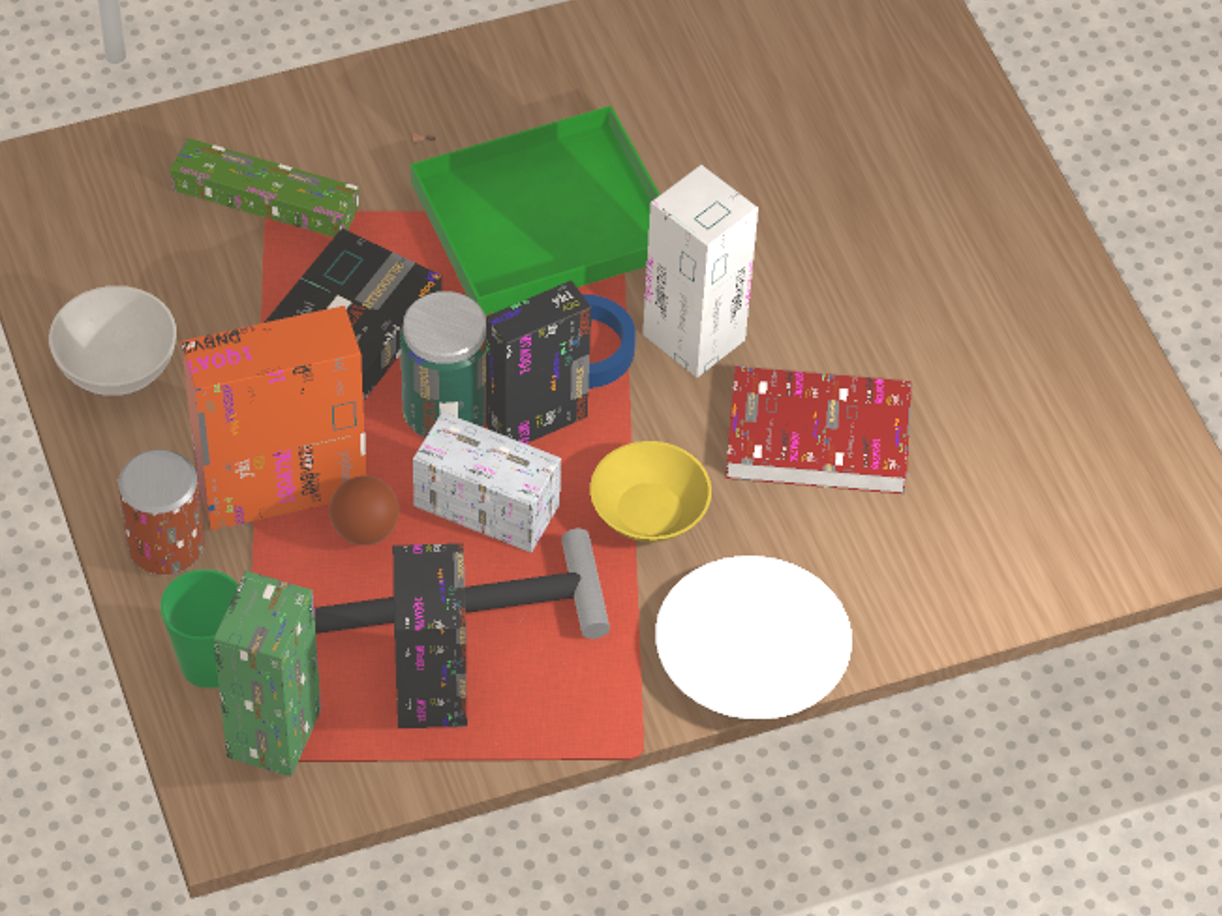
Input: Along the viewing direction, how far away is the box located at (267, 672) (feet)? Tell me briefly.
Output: Depth: 10.1 ft.
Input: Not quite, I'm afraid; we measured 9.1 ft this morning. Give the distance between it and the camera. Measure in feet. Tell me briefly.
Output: From what you told me, 9.1 ft.
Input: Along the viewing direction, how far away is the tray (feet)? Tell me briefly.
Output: 10.6 ft from the camera.
